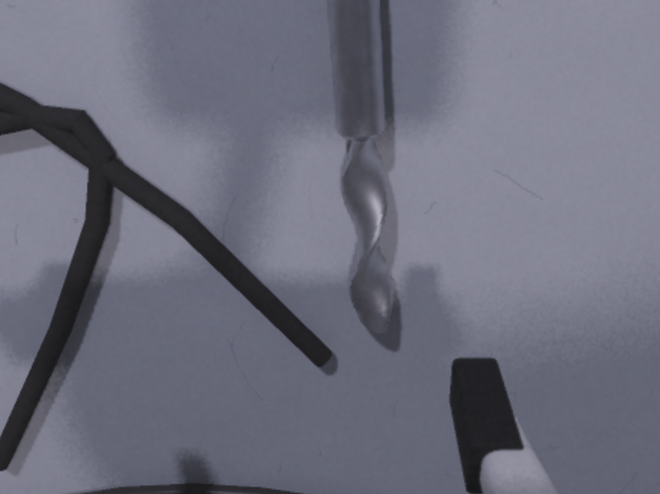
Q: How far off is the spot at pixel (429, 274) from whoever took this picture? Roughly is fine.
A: 18cm.
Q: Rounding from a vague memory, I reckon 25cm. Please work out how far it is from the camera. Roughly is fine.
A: 18cm.
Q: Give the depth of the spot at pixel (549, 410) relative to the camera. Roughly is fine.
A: 20cm.
